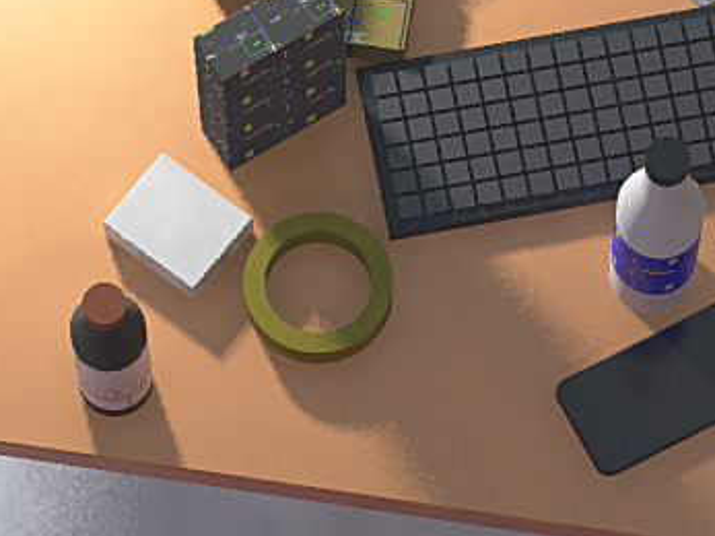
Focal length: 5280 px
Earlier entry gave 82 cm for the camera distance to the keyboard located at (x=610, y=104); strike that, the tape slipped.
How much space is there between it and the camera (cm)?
376 cm

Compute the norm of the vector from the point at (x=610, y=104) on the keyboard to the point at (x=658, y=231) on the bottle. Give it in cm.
20 cm

